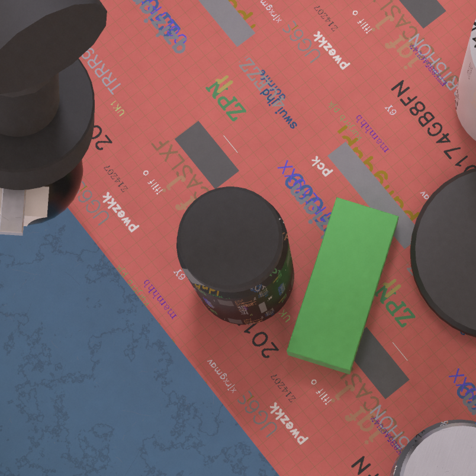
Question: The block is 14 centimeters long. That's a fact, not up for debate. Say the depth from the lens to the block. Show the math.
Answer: Actual size ≈ 14.0 cm, as given
Edge pixels: (317, 364), (367, 207)
Size in the image = sqrt((367 - 317)^2 + (364 - 207)^2) = 165 px
Focal length ≈ 1410 px
Distance from the camera = focal length * actual size / size in the image = 1410 * 14.0 / 165 = 119.6 cm
